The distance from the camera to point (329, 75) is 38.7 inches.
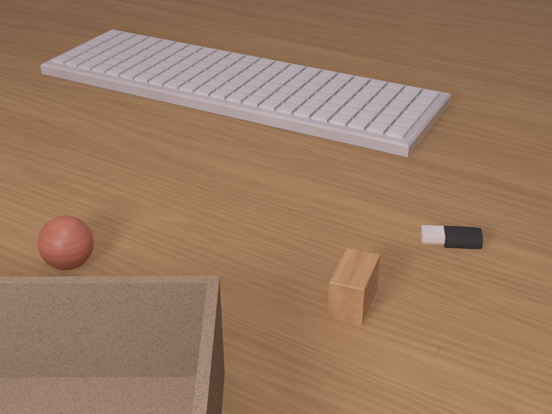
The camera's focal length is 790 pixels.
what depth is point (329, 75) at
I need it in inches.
38.7
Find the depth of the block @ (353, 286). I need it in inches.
23.5
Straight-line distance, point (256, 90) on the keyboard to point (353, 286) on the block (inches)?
16.4
